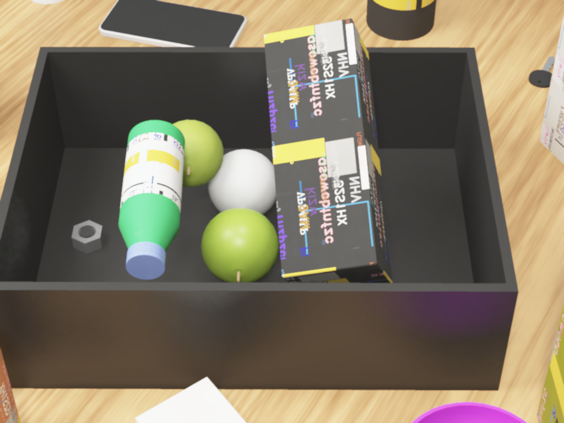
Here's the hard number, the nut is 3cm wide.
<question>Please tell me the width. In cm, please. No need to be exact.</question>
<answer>3cm.</answer>
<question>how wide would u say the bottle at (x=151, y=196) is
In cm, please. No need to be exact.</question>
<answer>5cm.</answer>
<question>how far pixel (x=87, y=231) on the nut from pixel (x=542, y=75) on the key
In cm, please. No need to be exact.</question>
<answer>55cm.</answer>
